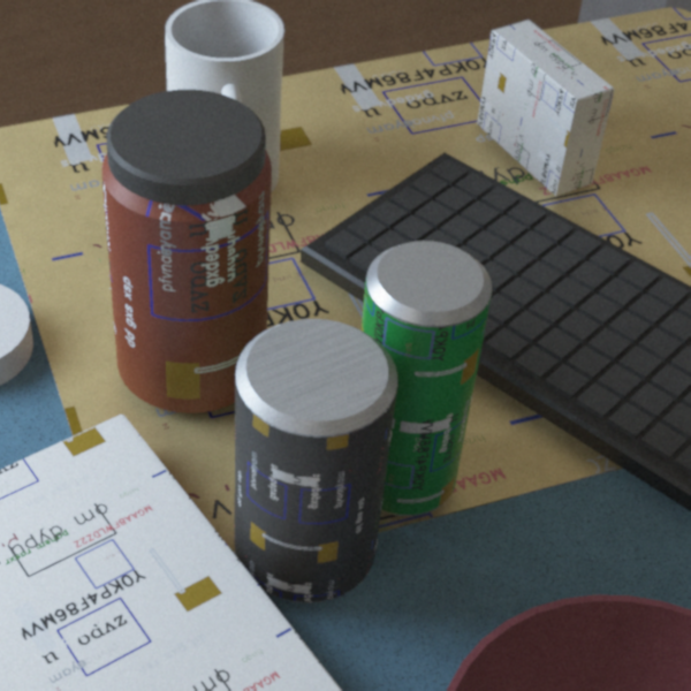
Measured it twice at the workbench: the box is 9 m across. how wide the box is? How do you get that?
9 m can't be right, so I'll go by the picture.
Depth ≈ 82.7 cm
Endpoints: (487, 63), (598, 153)
Apparent span = sqrt((598 - 487)^2 + (153 - 63)^2) = 143 px
Focal length ≈ 1350 px
Real span = depth * apparent span / focal length = 82.7 * 143 / 1350 = 8.8 cm
